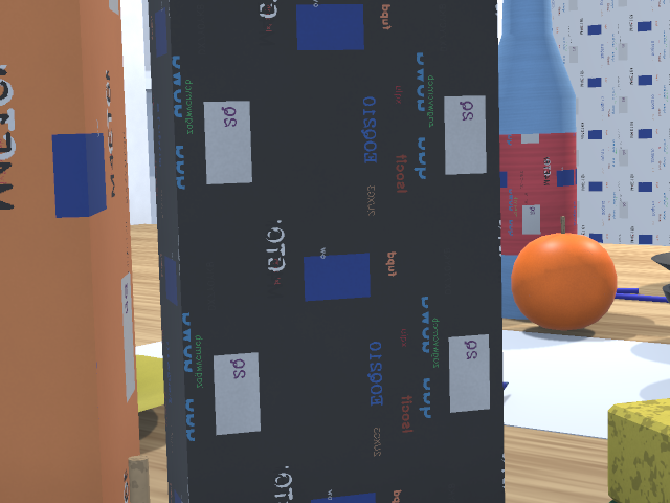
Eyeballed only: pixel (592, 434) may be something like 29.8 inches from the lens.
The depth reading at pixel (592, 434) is 19.9 inches.
